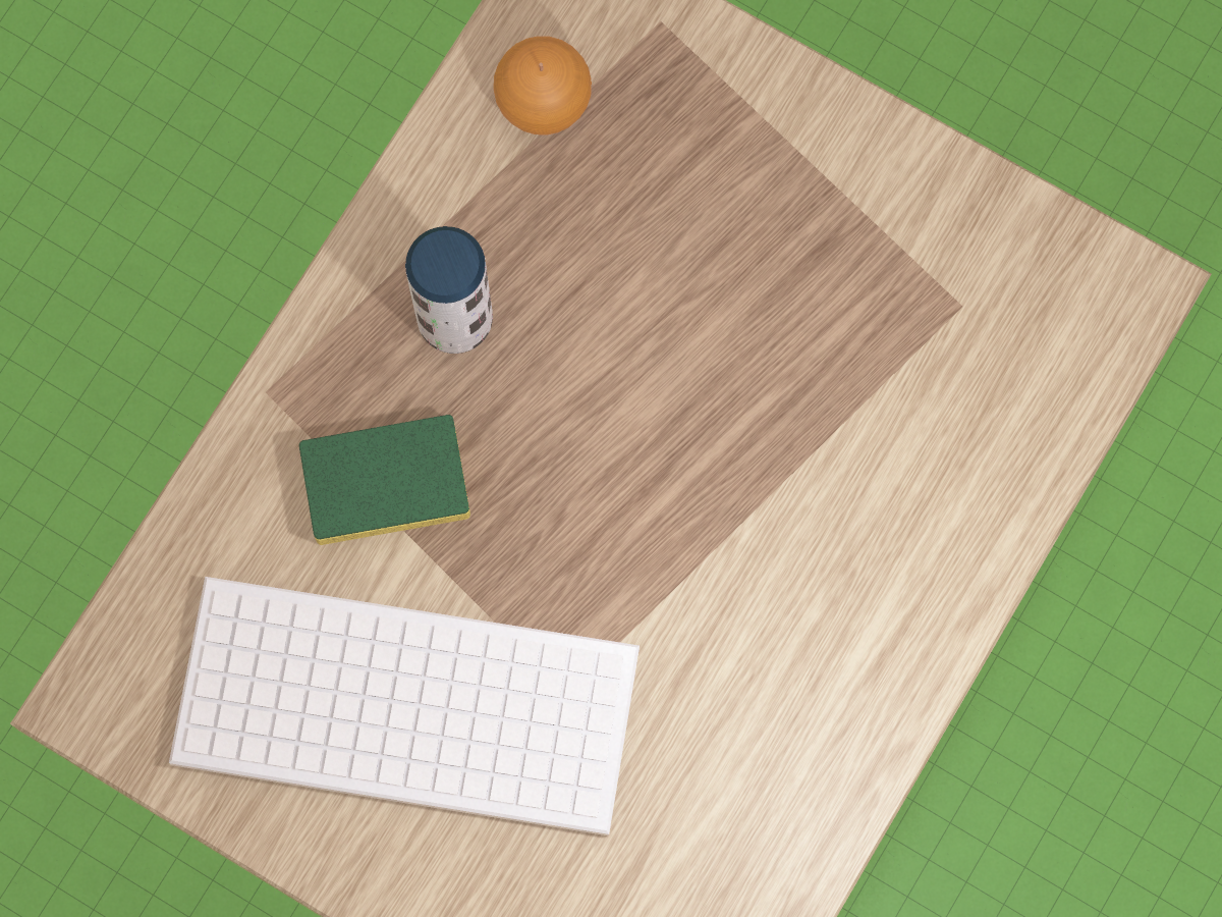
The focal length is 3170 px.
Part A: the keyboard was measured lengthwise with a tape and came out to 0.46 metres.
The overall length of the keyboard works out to 0.46 metres.
